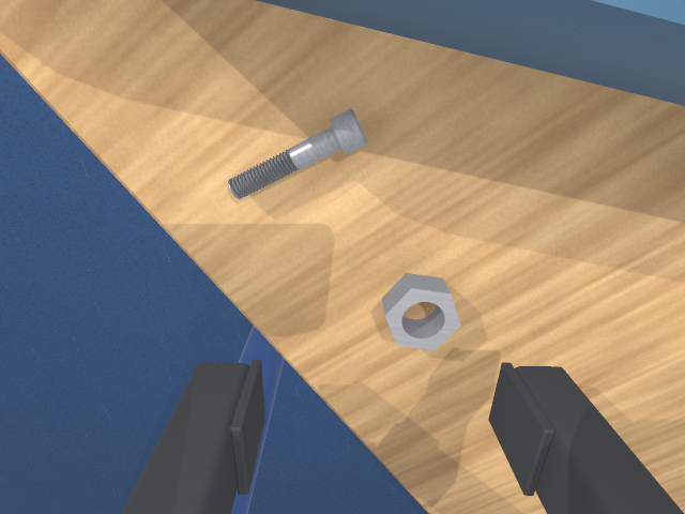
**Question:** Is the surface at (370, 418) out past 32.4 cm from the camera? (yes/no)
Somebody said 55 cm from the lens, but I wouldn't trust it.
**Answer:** no

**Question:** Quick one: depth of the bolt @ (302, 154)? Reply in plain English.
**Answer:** Estimated at 9.3 cm.

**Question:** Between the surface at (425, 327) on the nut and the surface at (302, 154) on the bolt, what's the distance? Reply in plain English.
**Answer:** Looks like 6.2 cm.

